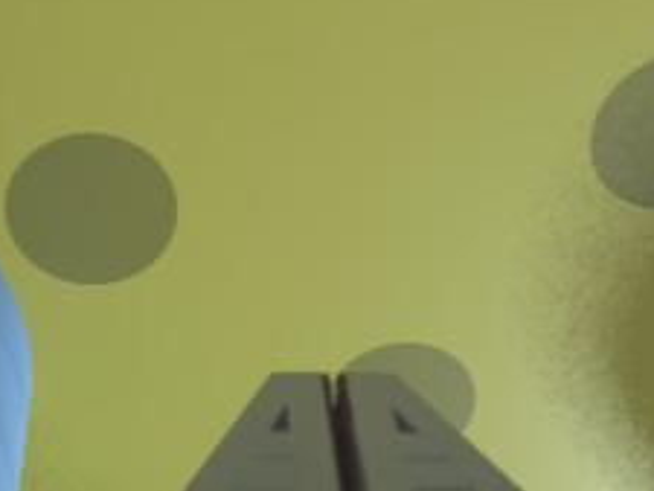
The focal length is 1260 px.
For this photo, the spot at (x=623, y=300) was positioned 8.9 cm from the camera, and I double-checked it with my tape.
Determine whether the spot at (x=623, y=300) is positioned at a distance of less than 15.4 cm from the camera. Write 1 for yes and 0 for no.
1
